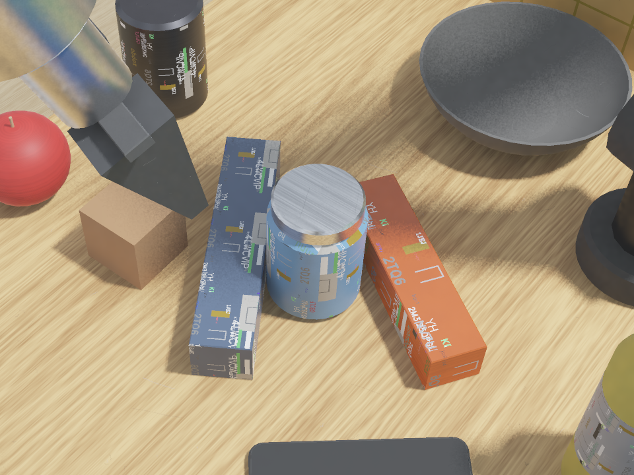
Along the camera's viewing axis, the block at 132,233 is 779 mm out.
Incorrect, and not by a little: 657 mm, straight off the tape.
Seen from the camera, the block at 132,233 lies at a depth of 657 mm.
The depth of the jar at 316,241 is 614 mm.
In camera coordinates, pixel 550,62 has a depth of 828 mm.
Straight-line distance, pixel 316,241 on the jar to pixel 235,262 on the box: 72 mm.
